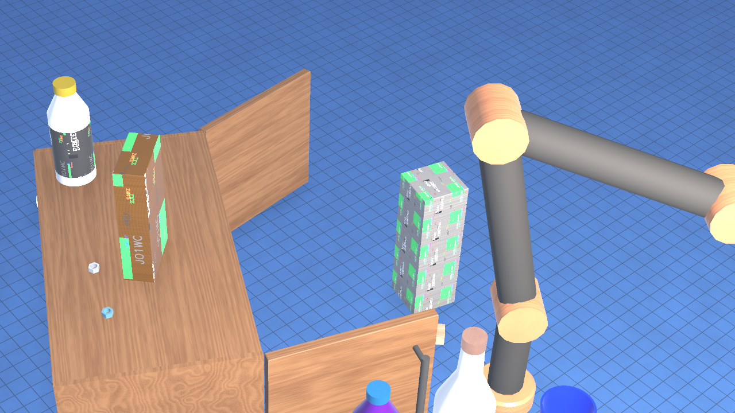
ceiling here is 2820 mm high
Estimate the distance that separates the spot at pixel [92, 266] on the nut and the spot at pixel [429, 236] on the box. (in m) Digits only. 0.49
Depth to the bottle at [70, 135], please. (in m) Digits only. 1.66
